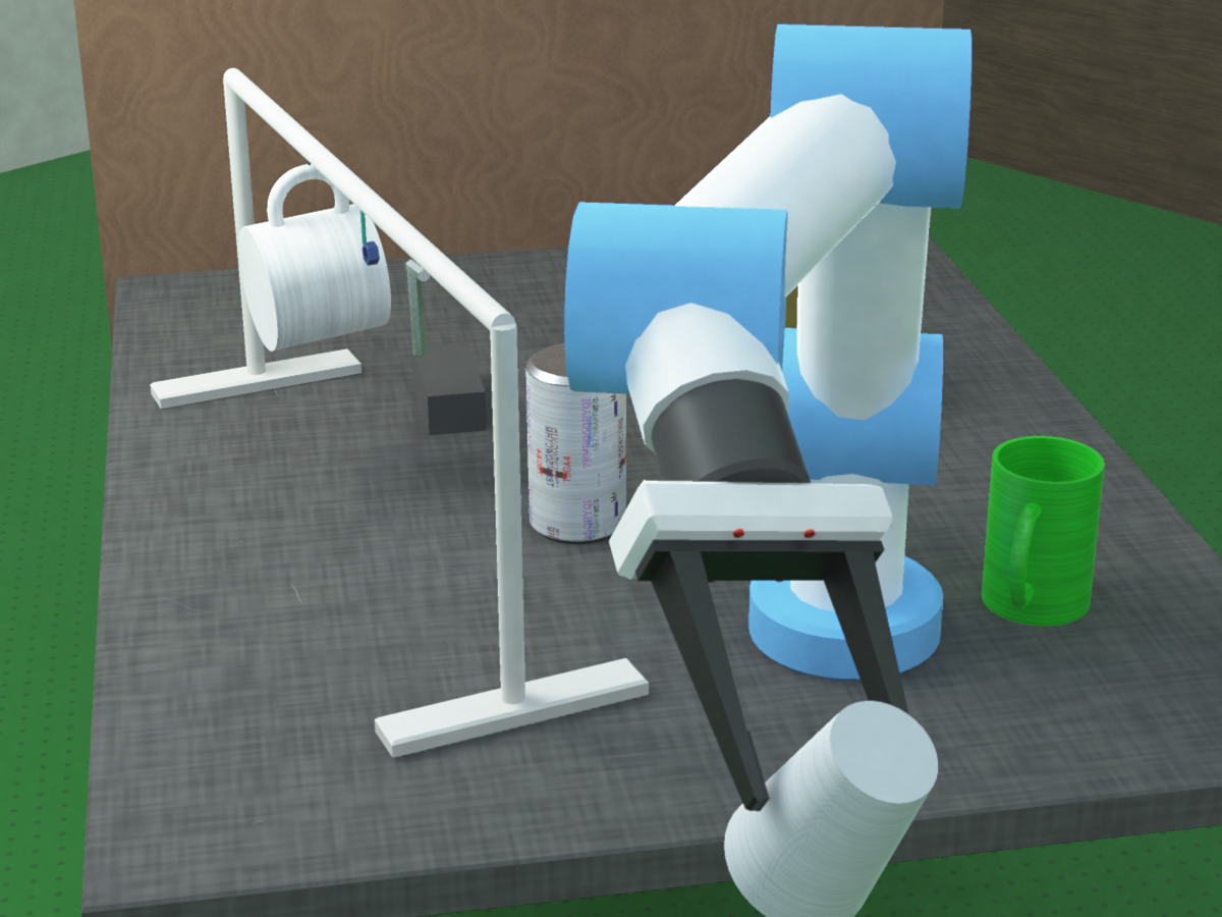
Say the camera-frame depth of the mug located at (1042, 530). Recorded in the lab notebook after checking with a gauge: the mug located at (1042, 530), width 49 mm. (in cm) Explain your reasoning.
Actual size ~ 4.9 cm (given)
Opposite edges: (987, 525), (1096, 536)
Size in pixels = sqrt((1096 - 987)**2 + (536 - 525)**2) = 110 px
Focal length ~ 2210 px
Depth = focal length * actual size / size in pixels = 2210 * 4.9 / 110 = 98.4 cm
